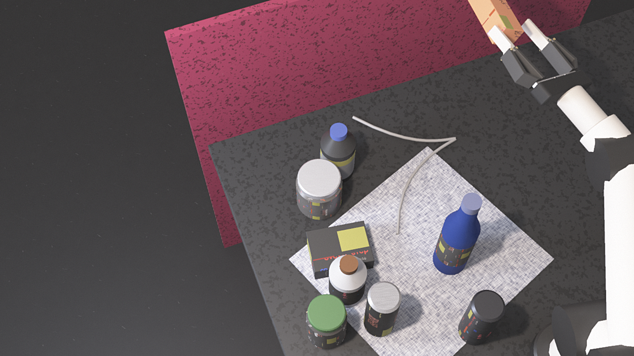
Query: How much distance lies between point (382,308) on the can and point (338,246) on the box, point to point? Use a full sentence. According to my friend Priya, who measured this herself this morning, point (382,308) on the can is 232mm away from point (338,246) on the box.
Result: Going straight from point (382,308) on the can to point (338,246) on the box covers 232mm.
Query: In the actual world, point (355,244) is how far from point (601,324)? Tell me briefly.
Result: Straight-line distance, point (355,244) to point (601,324): 531mm.
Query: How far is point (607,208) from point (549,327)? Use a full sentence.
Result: As the crow flies, point (607,208) to point (549,327) is 287mm.
